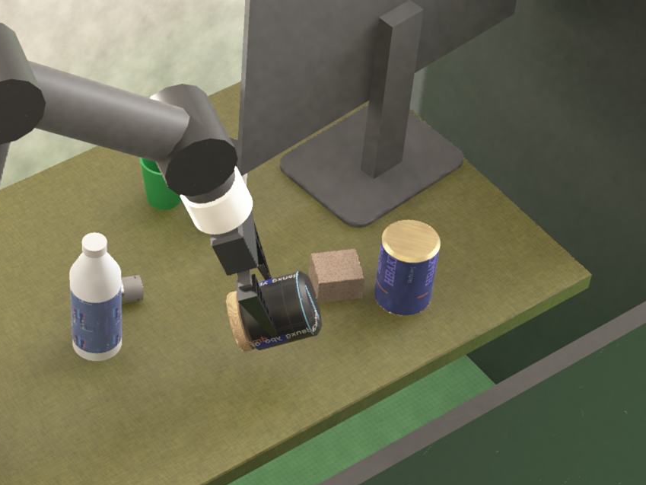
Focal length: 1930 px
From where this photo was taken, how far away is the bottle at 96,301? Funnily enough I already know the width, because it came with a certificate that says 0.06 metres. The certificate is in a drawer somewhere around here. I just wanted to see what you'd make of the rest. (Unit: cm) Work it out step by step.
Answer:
Real size ≈ 6.0 cm (given)
Endpoints: (71, 297), (121, 296)
Apparent size = √((121 - 71)² + (297 - 296)²) = 50 px
Depth = focal length · real size / apparent size = 1930 · 6.0 / 50 = 231.6 cm
